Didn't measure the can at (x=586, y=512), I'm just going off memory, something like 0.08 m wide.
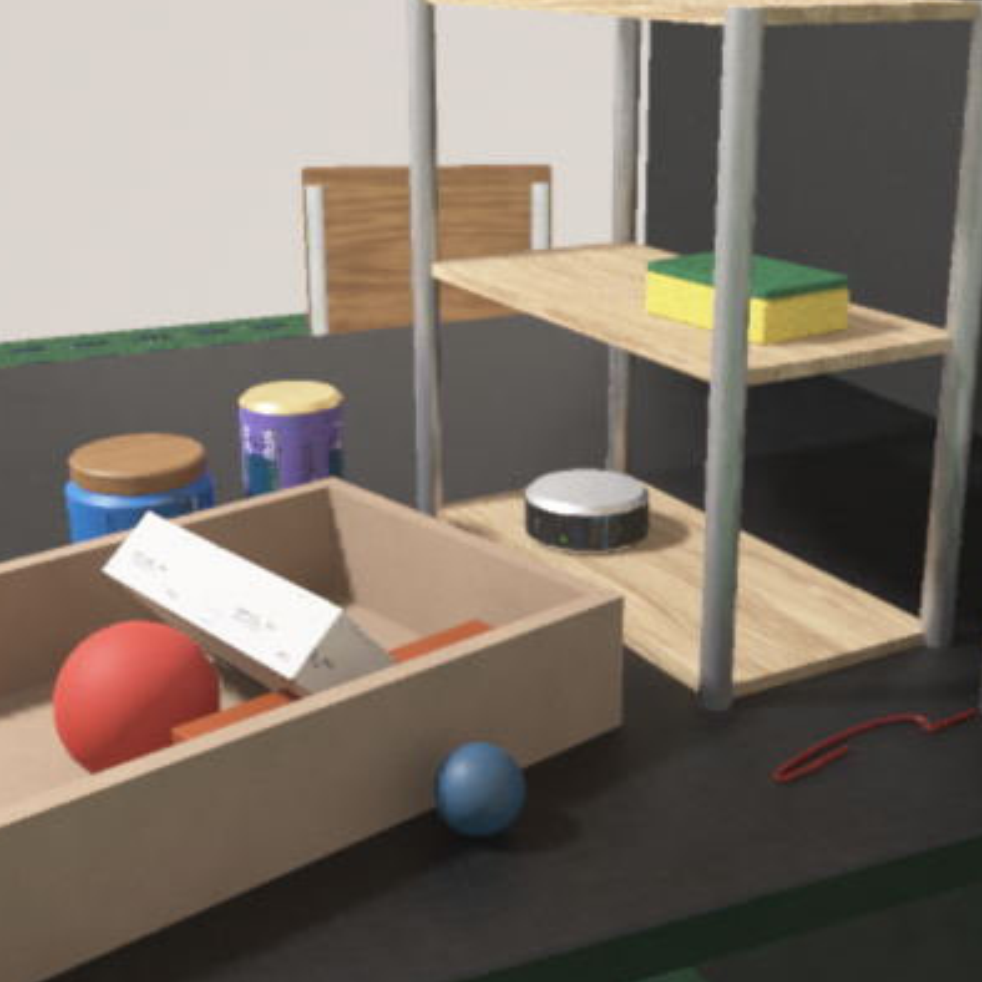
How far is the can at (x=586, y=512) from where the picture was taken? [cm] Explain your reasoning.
Actual size ≈ 8.0 cm
Endpoints: (527, 513), (646, 513)
Apparent size = 646 − 527 = 119 px
Focal length ≈ 1590 px
Depth = focal length × actual size ÷ apparent size = 1590 × 8.0 ÷ 119 = 106.9 cm
